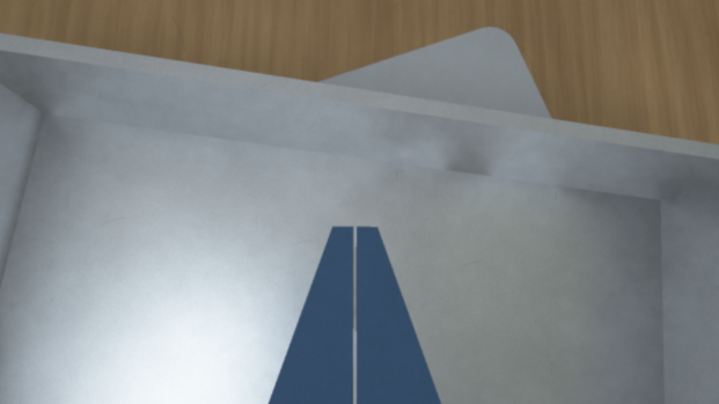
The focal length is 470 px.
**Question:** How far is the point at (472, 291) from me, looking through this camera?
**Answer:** Roughly 21.7 centimetres from the viewpoint.

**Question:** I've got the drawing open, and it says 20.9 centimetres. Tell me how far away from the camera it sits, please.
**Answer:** It's 20.9 centimetres.

